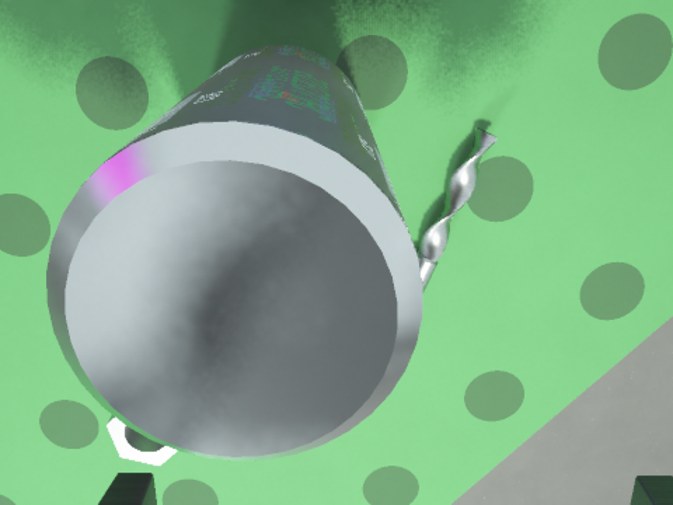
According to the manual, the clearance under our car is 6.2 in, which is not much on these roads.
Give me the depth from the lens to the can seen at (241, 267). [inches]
3.4 in.
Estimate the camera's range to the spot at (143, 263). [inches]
3.4 in.
